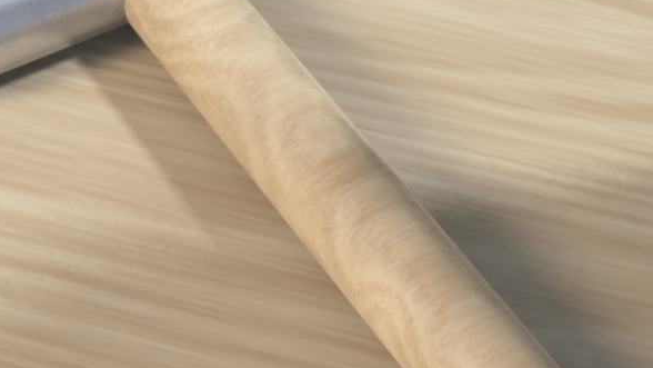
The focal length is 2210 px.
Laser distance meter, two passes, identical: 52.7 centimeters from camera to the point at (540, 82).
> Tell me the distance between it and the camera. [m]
That's given as 0.527 m.
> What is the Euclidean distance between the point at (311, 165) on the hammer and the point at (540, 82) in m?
It comes to 0.078 m.
